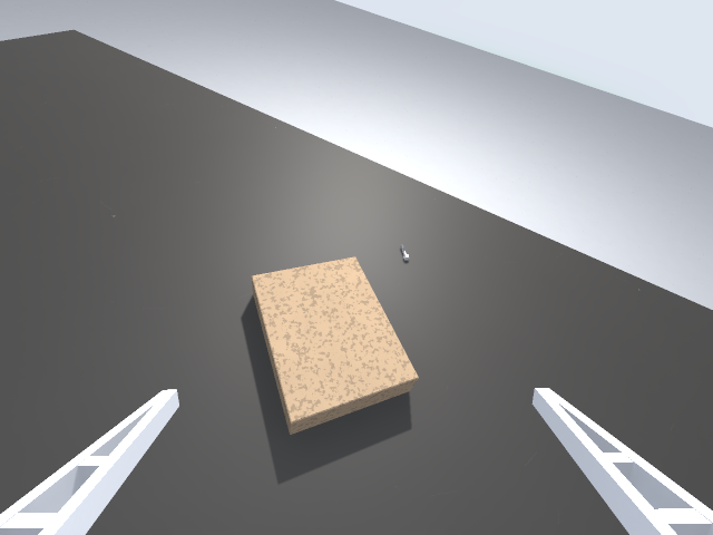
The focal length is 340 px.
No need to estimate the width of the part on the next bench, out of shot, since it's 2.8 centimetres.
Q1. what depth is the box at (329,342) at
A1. 30 centimetres

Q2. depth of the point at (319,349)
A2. 29.4 centimetres

